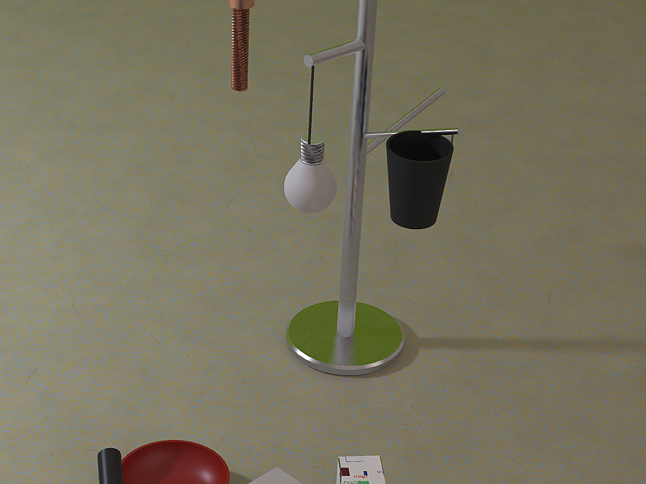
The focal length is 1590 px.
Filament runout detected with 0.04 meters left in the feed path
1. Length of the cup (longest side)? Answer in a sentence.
The longest visible dimension of the cup is 0.1 meters.
